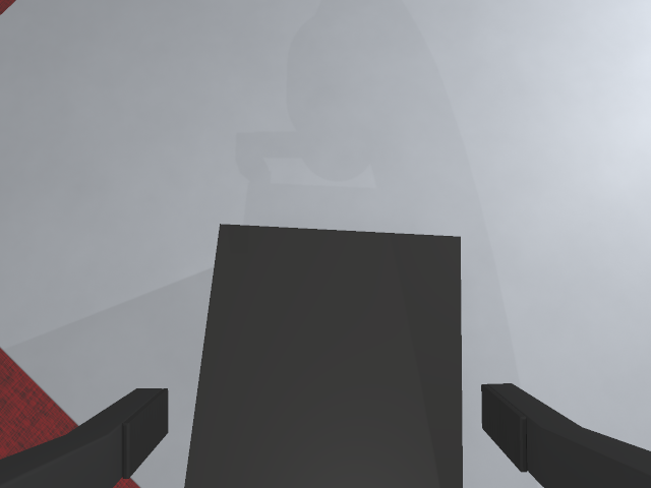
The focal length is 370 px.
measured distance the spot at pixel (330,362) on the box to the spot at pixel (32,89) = 405 millimeters
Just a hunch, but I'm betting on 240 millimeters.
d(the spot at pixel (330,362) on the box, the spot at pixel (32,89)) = 405 millimeters
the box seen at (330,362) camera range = 215 millimeters
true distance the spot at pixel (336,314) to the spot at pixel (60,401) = 255 millimeters
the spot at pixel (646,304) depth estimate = 296 millimeters
